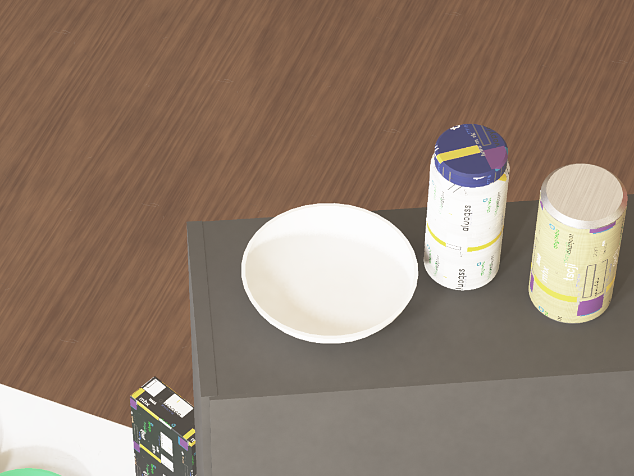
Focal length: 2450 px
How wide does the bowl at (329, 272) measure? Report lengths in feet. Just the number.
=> 0.5
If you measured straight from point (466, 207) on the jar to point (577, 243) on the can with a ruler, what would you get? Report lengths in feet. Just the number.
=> 0.3
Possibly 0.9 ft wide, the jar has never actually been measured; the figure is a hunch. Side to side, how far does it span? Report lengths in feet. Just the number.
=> 0.2
